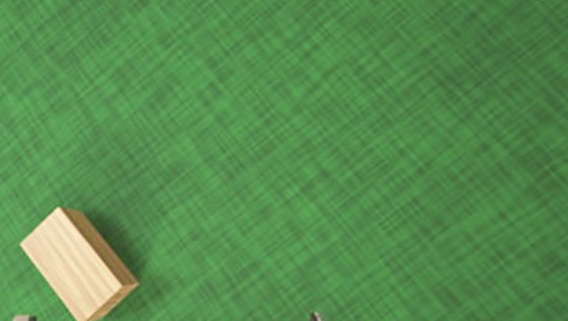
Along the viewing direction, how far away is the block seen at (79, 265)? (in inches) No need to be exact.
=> about 8 in
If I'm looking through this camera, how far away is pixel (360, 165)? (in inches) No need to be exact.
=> about 9 in
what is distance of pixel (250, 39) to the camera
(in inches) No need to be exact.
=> about 9 in
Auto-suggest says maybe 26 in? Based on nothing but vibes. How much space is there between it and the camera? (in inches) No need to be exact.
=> about 9 in
